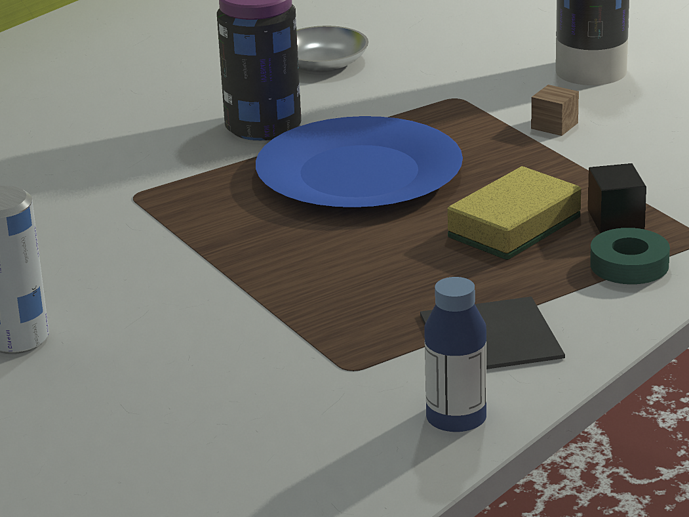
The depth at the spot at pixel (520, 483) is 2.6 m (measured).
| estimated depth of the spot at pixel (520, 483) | 2.6 m |
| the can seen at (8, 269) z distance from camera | 1.62 m |
